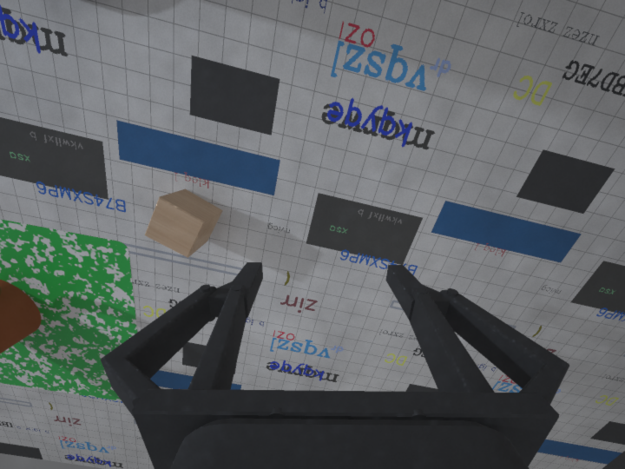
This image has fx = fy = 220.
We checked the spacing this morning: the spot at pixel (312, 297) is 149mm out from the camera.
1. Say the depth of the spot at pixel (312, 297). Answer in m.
0.149 m
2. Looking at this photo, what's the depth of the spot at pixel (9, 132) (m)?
0.116 m
